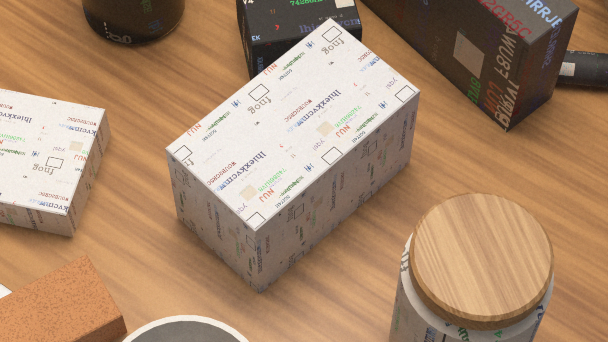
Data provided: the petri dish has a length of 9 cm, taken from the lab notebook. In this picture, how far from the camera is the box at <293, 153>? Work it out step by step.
Physical span ≈ 14.8 cm
Edge pixels: (196, 234), (389, 65)
Span in the image = √((389 − 196)² + (234 − 65)²) = 257 px
Focal length ≈ 1250 px
Depth = focal length × physical span / span in the image = 1250 × 14.8 / 257 = 72.0 cm
